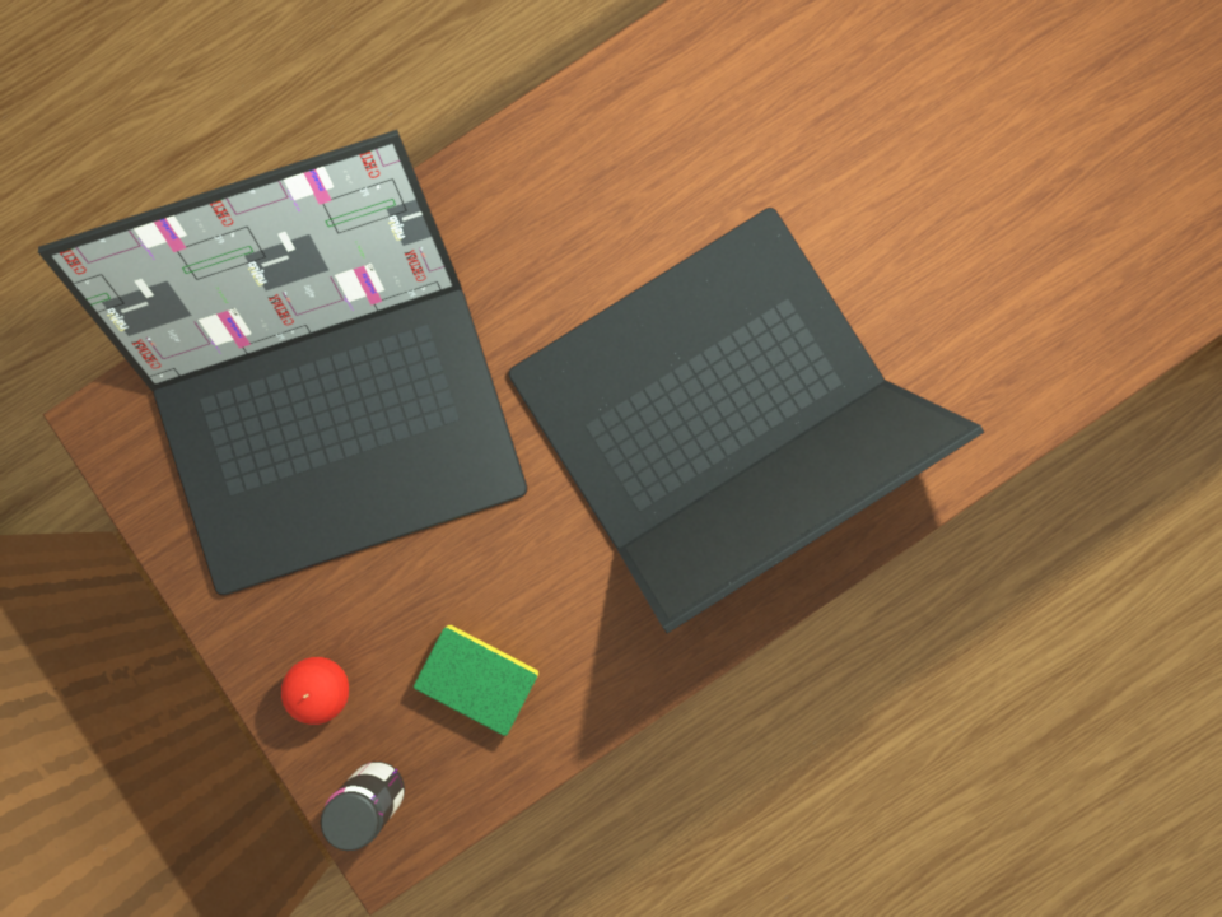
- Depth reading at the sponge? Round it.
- 125 cm
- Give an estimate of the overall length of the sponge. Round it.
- 11 cm
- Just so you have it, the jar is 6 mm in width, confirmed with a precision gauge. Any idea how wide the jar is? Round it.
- I think there's been a mix-up: it looks like 6 cm, not 6 mm.
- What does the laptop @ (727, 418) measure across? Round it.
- 35 cm
